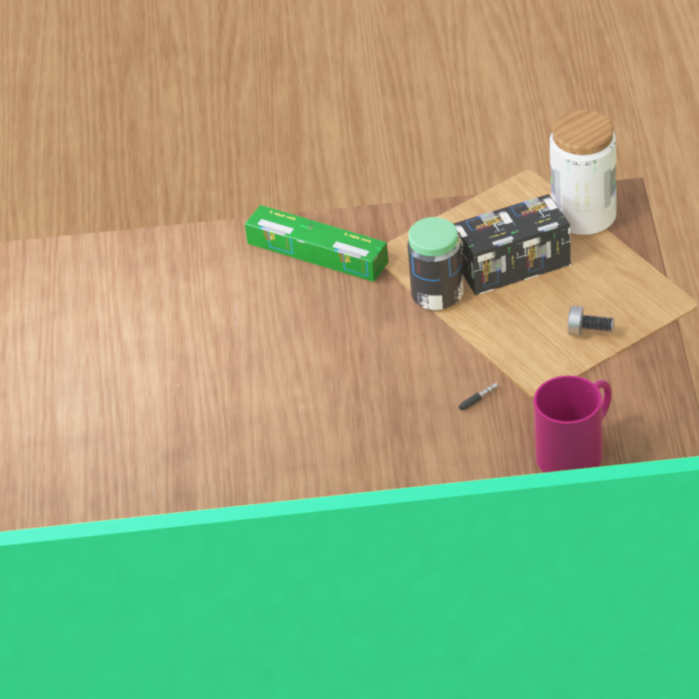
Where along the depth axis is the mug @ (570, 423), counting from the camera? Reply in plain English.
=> The depth is 10.1 feet.
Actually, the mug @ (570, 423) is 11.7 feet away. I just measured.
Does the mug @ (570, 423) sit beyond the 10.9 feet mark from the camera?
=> yep
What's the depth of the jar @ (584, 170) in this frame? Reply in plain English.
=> Depth: 12.9 feet.
